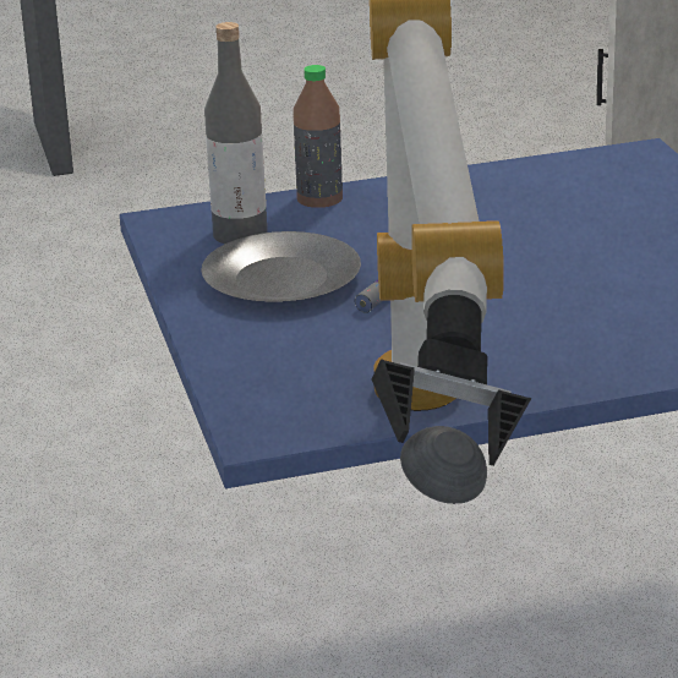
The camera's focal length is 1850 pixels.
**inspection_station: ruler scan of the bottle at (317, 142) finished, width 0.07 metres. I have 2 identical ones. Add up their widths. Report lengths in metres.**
0.14 metres.

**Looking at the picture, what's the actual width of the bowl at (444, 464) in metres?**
0.08 metres.

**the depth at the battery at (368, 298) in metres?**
2.57 metres.

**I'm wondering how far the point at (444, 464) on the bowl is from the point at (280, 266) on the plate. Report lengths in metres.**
0.96 metres.

